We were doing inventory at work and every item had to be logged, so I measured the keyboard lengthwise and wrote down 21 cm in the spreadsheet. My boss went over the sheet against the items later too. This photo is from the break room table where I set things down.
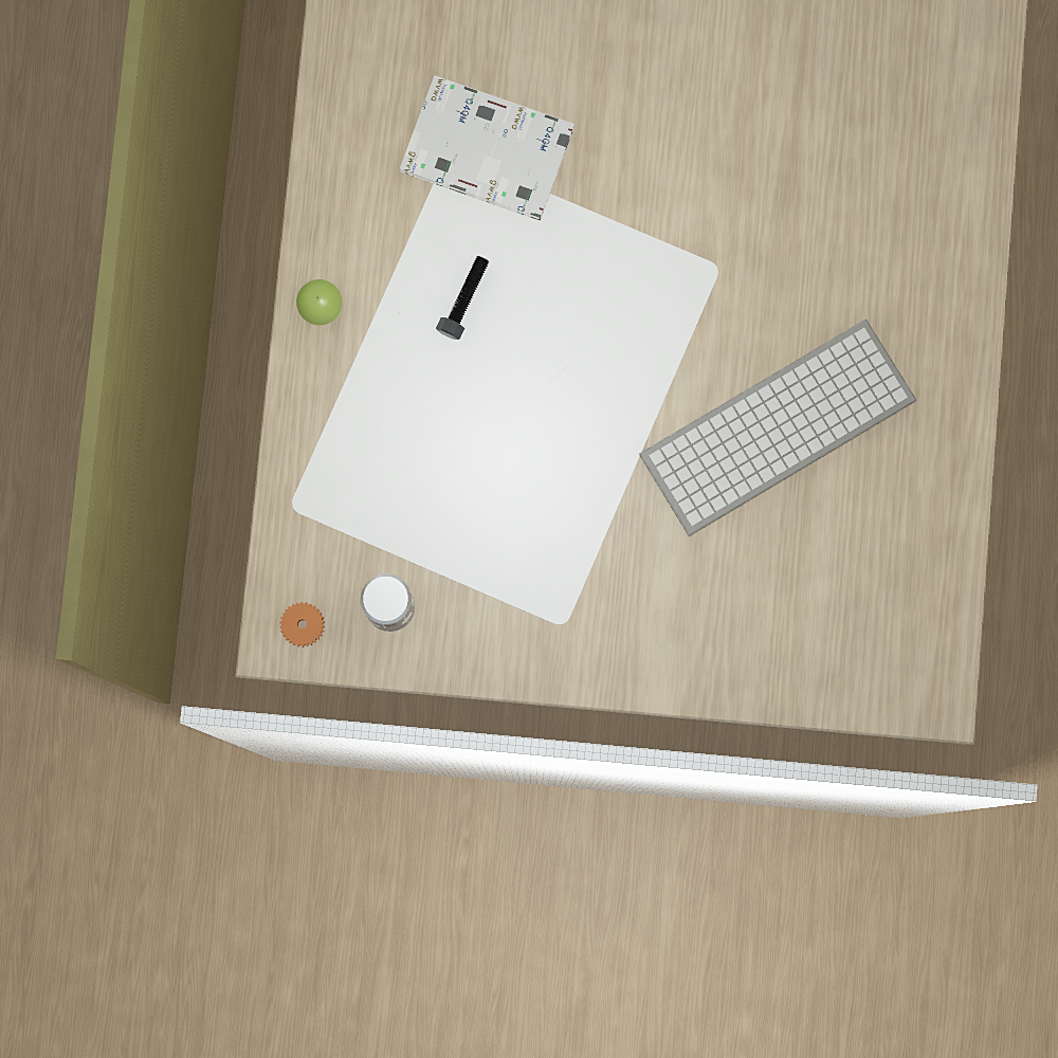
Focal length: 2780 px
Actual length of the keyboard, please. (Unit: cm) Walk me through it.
True span ≈ 21.0 cm (your figure)
There's nothing to calculate: the length is 21.0 cm.
